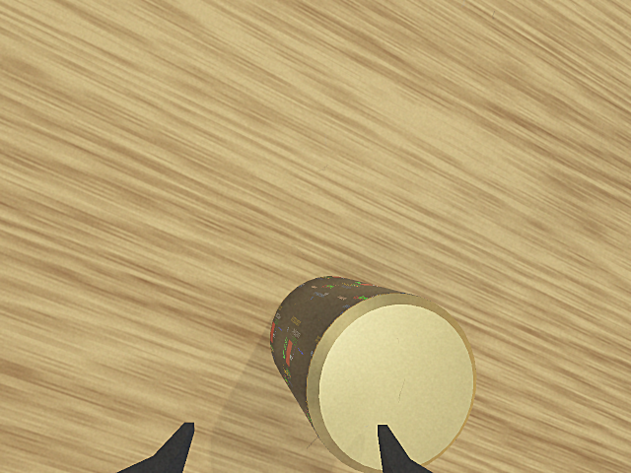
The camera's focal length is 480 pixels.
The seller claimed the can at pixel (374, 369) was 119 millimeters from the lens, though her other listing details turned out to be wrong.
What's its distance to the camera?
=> About 189 millimeters.
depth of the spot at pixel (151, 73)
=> It's 275 millimeters away.
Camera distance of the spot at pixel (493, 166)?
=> Roughly 326 millimeters from the viewpoint.
